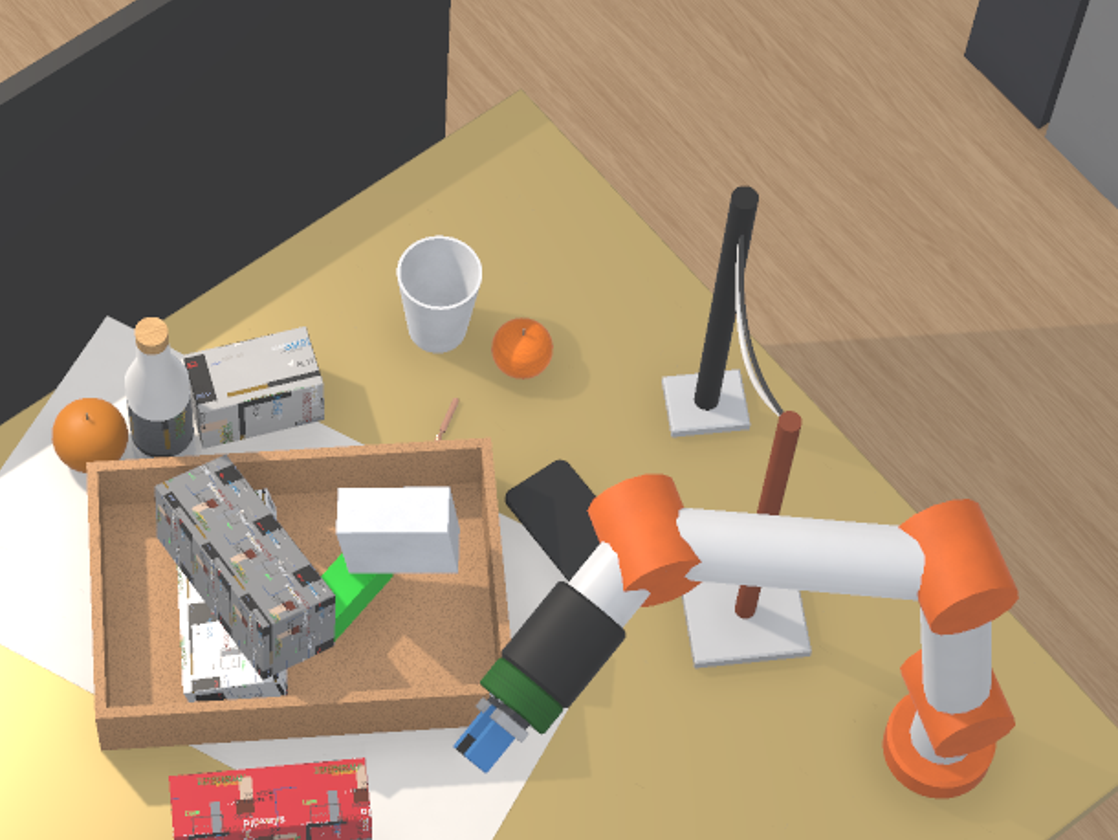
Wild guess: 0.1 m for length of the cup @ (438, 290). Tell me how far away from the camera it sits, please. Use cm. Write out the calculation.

Real span ≈ 11.2 cm
Endpoints: (439, 237), (439, 351)
Apparent span = 351 - 237 = 114 px
Focal length ≈ 3350 px
Depth = focal length * real span / apparent span = 3350 * 11.2 / 114 = 329.1 cm
